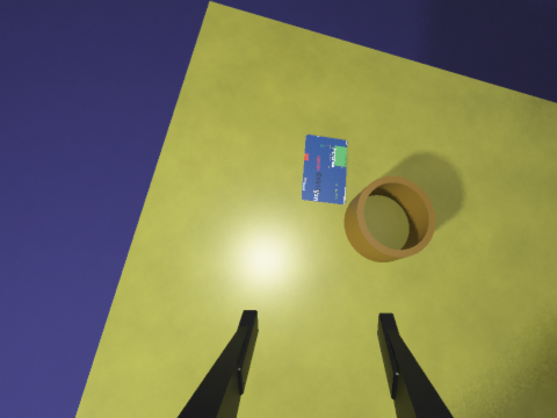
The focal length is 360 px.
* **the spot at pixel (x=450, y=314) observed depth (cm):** 42
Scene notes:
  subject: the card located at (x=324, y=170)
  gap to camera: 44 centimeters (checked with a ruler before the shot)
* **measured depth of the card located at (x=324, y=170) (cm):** 44
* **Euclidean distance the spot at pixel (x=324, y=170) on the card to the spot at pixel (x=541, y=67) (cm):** 181
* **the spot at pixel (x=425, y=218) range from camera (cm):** 40
